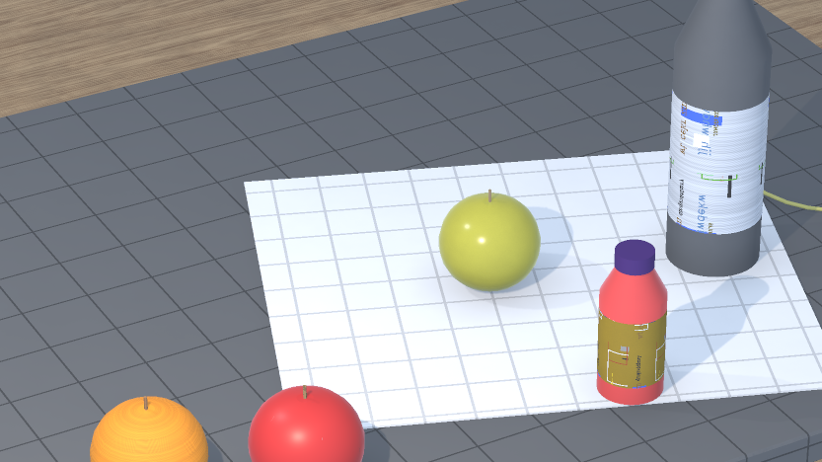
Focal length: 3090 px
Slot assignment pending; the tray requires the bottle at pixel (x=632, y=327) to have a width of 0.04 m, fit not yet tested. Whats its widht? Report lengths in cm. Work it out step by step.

Distance from the camera ≈ 228.3 cm
Edge pixels: (598, 320), (665, 323)
Size in pixels = √((665 − 598)² + (323 − 320)²) = 67 px
True size = distance from the camera × size in pixels / focal length = 228.3 × 67 / 3090 = 5.0 cm
